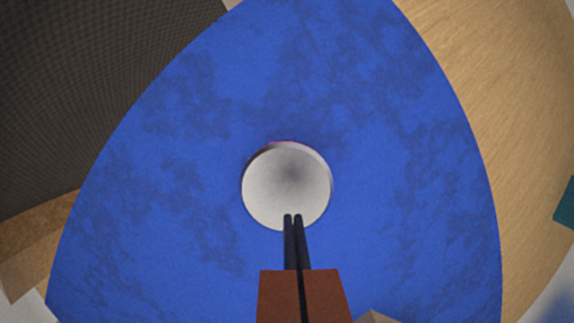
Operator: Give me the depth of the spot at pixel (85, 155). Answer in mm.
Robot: 634 mm
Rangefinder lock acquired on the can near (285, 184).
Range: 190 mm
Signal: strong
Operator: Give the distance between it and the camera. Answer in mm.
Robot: 190 mm
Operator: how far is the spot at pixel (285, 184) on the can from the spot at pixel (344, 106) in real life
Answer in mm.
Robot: 101 mm
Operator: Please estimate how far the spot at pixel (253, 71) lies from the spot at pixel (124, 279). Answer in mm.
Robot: 394 mm
